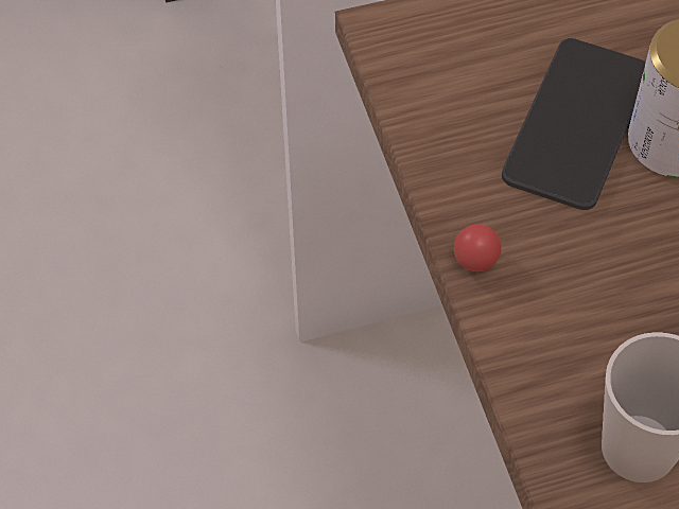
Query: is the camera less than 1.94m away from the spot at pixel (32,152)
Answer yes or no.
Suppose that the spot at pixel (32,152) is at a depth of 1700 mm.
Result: Yes.
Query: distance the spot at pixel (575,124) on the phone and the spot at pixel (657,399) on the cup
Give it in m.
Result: 0.199m.
